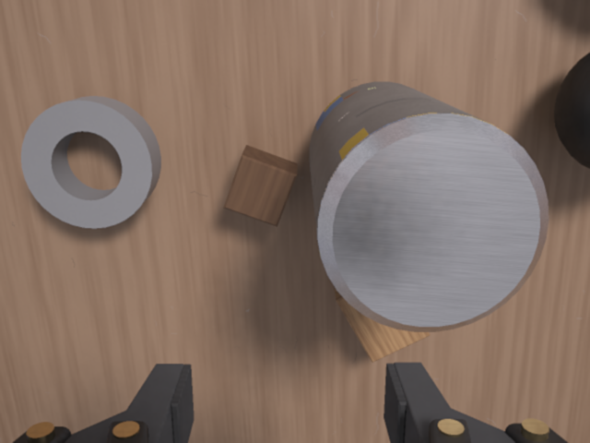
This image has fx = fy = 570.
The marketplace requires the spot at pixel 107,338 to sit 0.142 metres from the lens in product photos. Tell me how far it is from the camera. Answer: 0.308 metres.
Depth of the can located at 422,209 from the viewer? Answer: 0.158 metres.
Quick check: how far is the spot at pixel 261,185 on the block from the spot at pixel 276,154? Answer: 0.028 metres.
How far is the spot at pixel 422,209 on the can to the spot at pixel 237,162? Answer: 0.138 metres.
